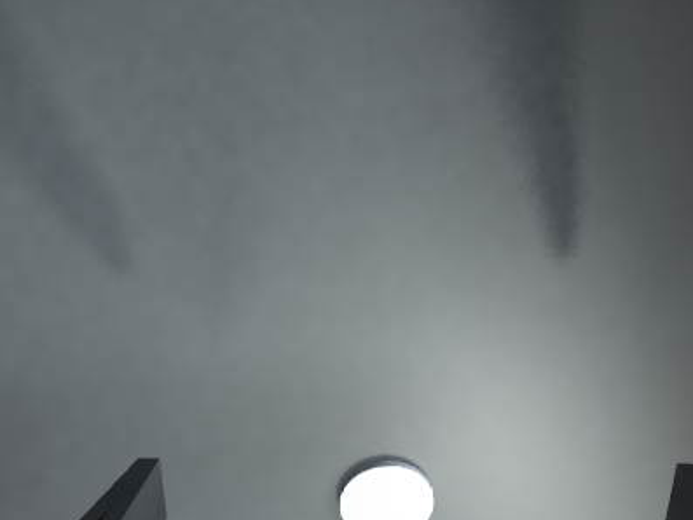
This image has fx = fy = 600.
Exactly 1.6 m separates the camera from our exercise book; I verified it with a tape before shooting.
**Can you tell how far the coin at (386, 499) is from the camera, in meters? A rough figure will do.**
Roughly 0.14 m.

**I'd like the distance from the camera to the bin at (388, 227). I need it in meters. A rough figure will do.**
Roughly 0.12 m.

